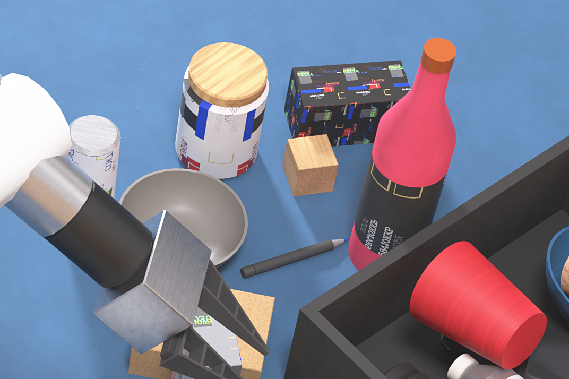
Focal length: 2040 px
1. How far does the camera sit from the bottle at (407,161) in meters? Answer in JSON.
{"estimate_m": 1.93}
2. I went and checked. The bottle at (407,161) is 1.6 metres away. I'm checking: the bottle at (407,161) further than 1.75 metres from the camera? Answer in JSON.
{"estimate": false}
